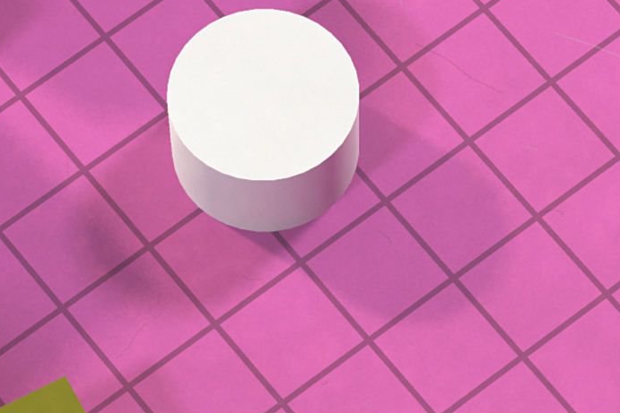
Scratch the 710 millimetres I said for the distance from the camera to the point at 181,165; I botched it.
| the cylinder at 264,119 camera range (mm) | 966 |
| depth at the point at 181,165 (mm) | 979 |
